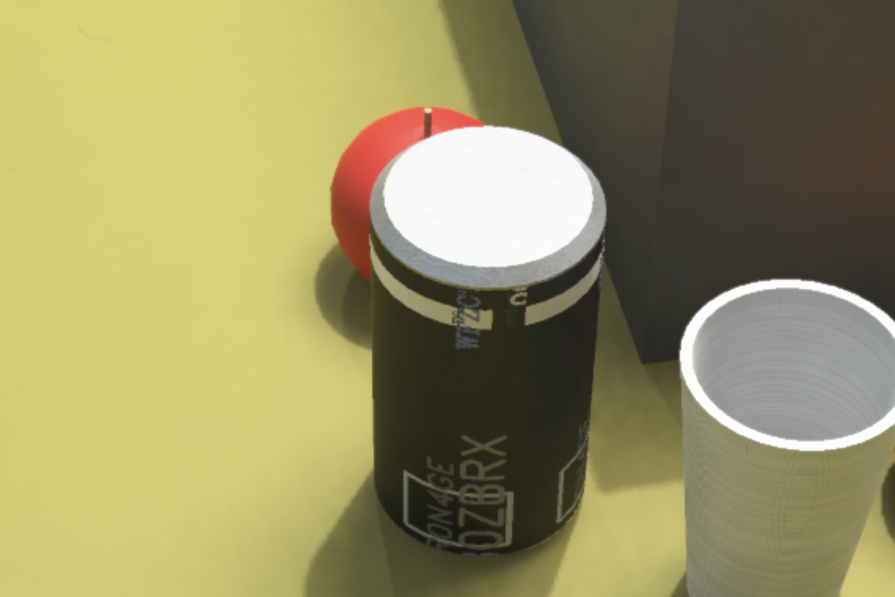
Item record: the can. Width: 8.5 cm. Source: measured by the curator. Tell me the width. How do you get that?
True size = 8.5 cm, as given
There's nothing to calculate: the width is 8.5 cm.
